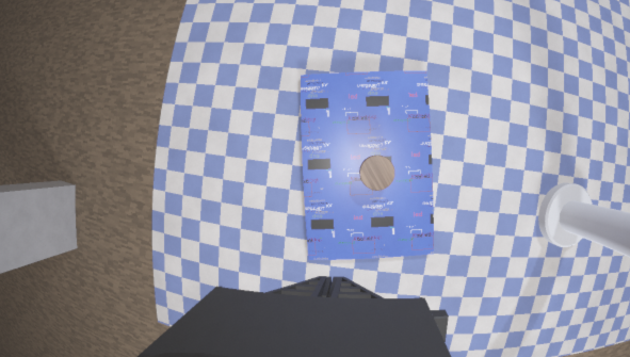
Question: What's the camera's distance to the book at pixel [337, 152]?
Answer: 36.7 cm.

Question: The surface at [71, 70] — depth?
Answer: 117.8 cm.

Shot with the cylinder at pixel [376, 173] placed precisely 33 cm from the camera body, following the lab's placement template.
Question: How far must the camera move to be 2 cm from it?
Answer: 31 cm.

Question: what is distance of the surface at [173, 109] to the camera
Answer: 39.9 cm.

